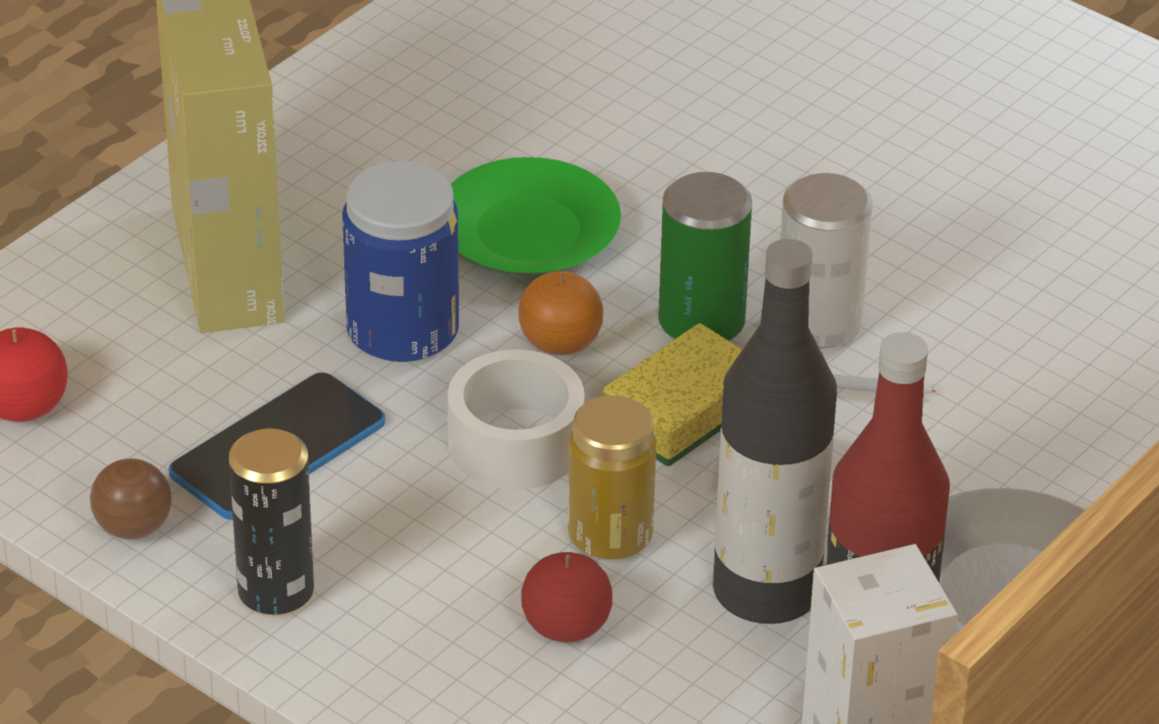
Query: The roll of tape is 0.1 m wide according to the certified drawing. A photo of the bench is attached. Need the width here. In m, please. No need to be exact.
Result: 0.1 m
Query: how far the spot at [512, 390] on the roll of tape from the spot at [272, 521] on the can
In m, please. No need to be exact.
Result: Approximately 0.3 m
